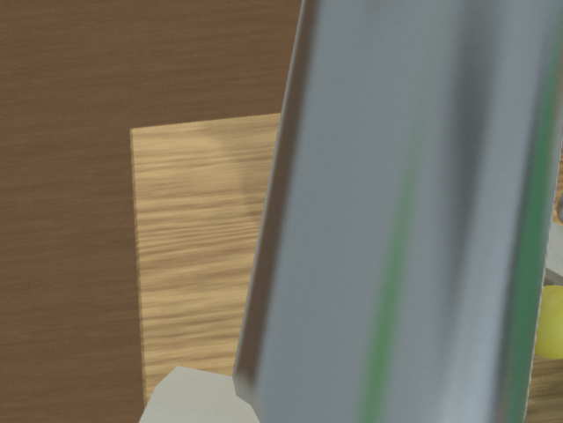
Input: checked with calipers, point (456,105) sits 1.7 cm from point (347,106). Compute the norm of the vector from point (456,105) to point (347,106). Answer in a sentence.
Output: It comes to 1.7 cm.
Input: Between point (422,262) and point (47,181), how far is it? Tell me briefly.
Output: Straight line: 141.5 cm.
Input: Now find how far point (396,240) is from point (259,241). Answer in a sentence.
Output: It comes to 3 cm.
